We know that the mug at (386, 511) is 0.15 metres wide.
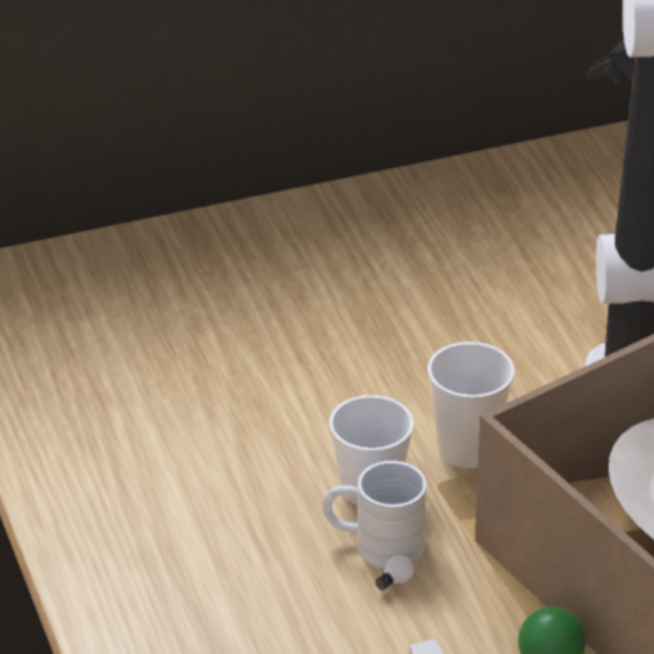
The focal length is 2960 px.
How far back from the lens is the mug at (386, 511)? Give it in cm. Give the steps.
True span = 15.0 cm (as stated)
Endpoints: (324, 514), (424, 514)
Span in pixels = 424 - 324 = 100 px
Distance = focal length * true span / span in pixels = 2960 * 15.0 / 100 = 444.0 cm
